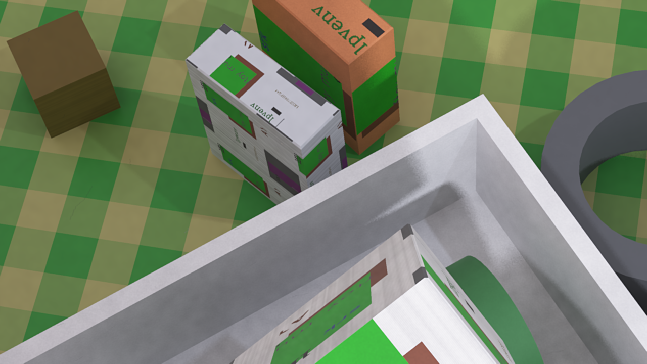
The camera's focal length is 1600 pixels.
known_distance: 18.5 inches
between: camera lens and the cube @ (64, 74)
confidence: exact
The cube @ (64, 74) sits 18.5 inches from the camera.
